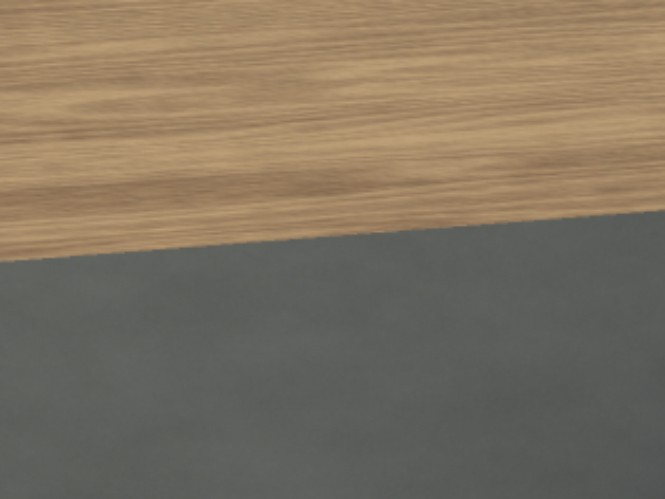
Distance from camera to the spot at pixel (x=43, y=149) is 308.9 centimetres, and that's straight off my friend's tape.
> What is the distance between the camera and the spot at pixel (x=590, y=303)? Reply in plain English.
It's 109.4 centimetres away.
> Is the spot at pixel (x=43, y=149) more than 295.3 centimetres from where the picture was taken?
Yes
